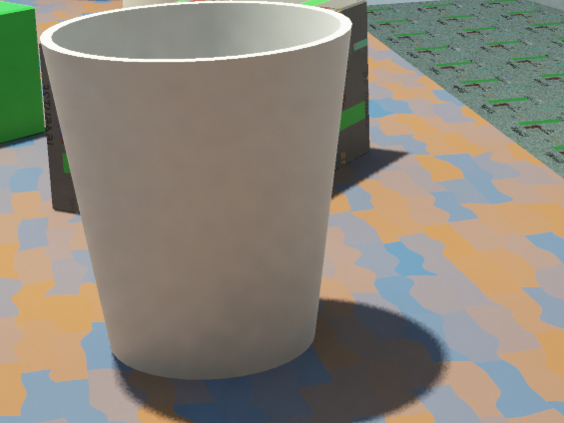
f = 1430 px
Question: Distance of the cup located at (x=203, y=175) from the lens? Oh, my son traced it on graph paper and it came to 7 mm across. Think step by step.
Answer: 7 mm can't be right, so I'll go by the picture.
Real size ~ 7.2 cm
Endpoints: (75, 190), (331, 190)
Size in the image = 331 - 75 = 256 px
Distance from the camera = focal length * real size / size in the image = 1430 * 7.2 / 256 = 40.2 cm
